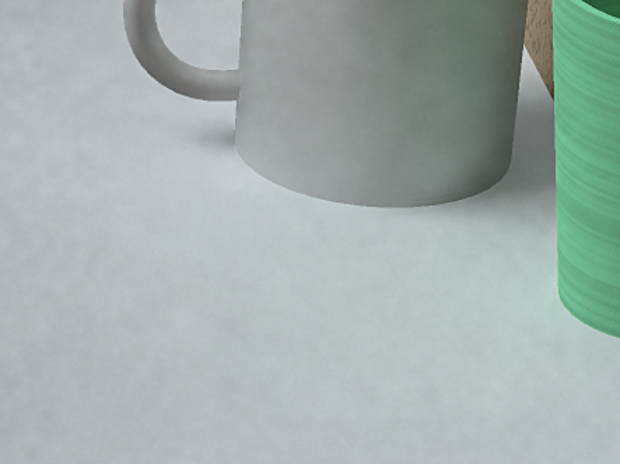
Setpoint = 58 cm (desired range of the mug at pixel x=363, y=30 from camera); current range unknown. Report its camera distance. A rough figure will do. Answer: About 80 cm from the camera.
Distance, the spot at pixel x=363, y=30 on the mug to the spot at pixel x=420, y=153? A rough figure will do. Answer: 4 cm or so.
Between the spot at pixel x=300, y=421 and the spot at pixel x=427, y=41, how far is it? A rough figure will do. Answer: I get 15 cm.
